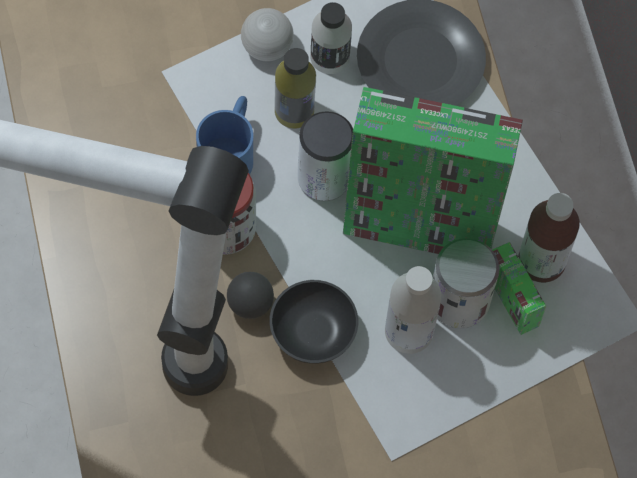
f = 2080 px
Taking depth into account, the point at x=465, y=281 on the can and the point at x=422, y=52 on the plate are 0.37 m apart.
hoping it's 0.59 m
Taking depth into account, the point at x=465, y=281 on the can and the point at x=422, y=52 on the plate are 0.37 m apart.
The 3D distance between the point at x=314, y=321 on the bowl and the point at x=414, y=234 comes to 0.16 m.
